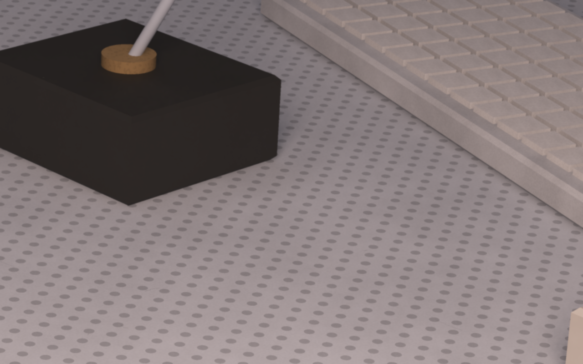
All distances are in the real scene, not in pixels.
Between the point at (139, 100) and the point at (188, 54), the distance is 6 cm.
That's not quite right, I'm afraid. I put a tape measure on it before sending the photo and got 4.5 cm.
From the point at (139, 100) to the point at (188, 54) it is 4.5 cm.
